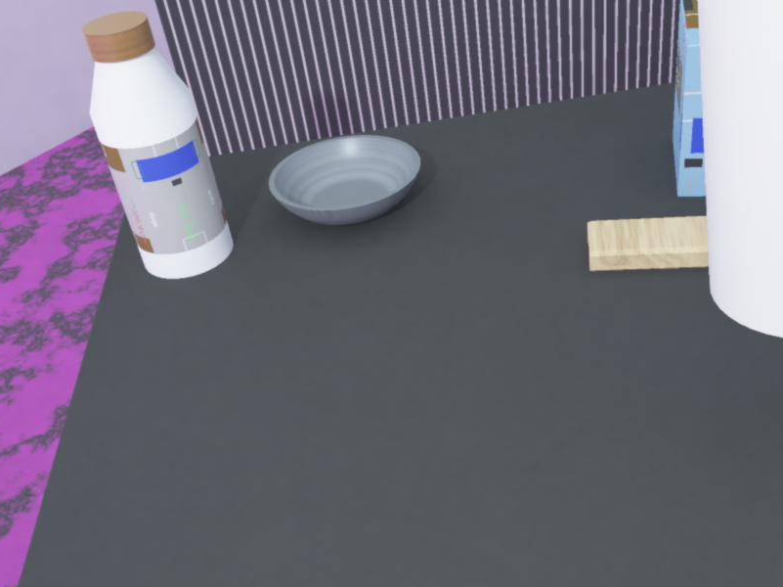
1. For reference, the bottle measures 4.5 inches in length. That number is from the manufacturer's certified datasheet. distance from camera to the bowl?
about 18.3 inches
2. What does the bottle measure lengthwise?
4.5 inches
